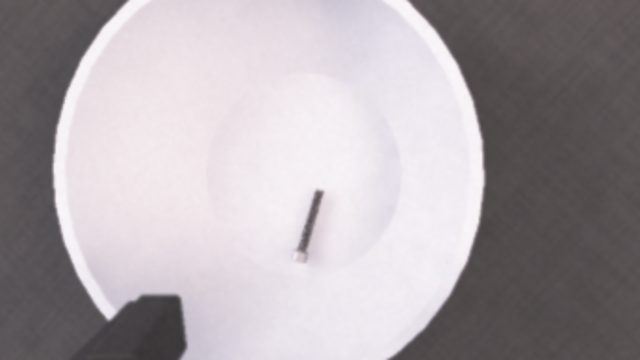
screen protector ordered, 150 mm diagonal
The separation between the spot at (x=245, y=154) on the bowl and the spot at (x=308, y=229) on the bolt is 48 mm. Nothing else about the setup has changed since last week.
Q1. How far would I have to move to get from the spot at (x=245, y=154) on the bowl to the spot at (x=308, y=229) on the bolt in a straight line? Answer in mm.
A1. 48 mm

